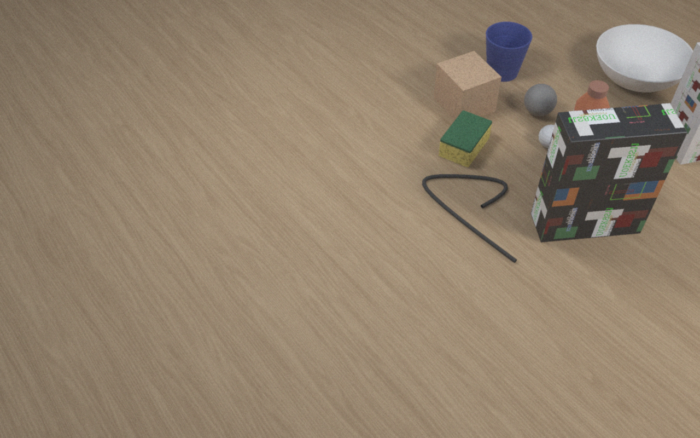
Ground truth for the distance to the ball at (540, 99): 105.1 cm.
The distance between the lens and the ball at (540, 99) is 105.1 cm.
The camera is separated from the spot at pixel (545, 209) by 89.7 cm.
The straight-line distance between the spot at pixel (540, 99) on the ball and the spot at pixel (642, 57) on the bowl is 24.5 cm.
